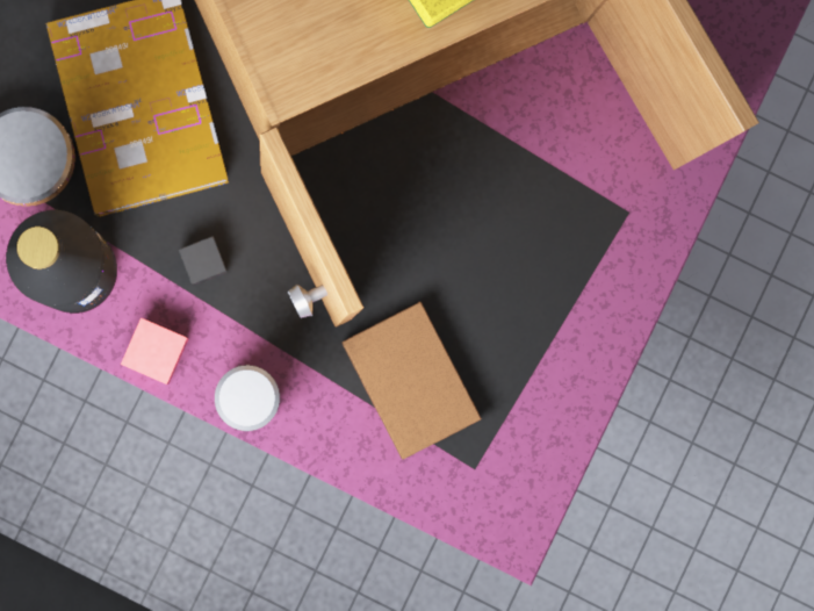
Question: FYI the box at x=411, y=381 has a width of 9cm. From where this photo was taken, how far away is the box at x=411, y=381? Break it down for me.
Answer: Real size ≈ 9.0 cm, as given
Edge pixels: (371, 401), (451, 360)
Apparent size = √((451 − 371)² + (401 − 360)²) = 90 px
Focal length ≈ 2110 px
Depth = focal length × real size ÷ apparent size = 2110 × 9.0 ÷ 90 = 211.0 cm
